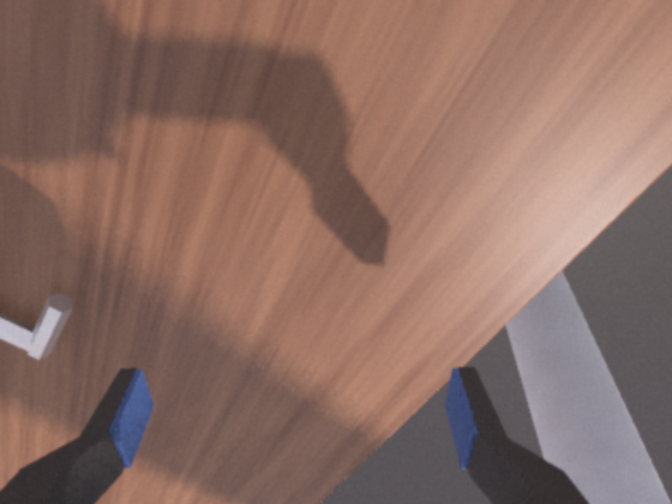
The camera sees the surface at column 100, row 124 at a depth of 0.132 m.
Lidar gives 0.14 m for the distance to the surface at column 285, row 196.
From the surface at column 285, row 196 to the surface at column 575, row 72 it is 0.076 m.
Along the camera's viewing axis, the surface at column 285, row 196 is 0.14 m out.
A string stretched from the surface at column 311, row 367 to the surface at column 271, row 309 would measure 0.032 m.
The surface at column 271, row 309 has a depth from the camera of 0.165 m.
